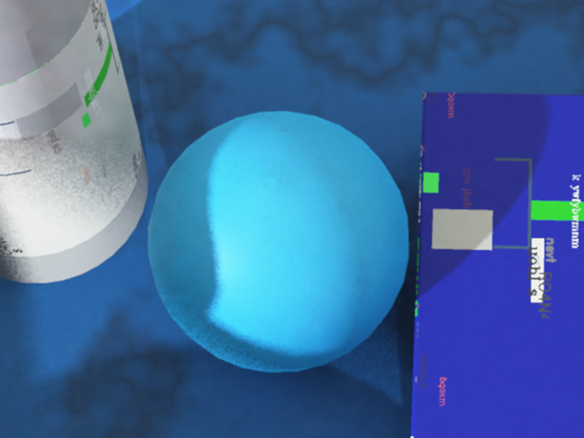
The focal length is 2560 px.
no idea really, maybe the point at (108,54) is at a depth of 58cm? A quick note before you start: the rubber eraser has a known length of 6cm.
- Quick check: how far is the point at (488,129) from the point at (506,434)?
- Roughly 7.2cm
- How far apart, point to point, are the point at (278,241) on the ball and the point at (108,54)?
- Roughly 5.2cm
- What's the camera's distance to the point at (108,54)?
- Roughly 53.1cm
